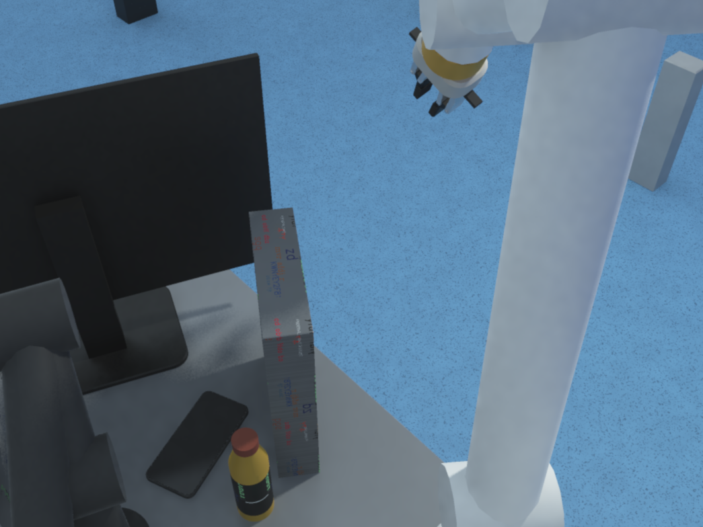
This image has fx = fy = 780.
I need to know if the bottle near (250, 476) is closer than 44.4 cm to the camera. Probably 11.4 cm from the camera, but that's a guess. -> No
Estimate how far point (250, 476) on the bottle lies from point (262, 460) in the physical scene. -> The straight-line distance between point (250, 476) on the bottle and point (262, 460) is 2.1 cm.
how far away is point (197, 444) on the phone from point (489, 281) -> A string stretched from point (197, 444) on the phone to point (489, 281) would measure 152.6 cm.
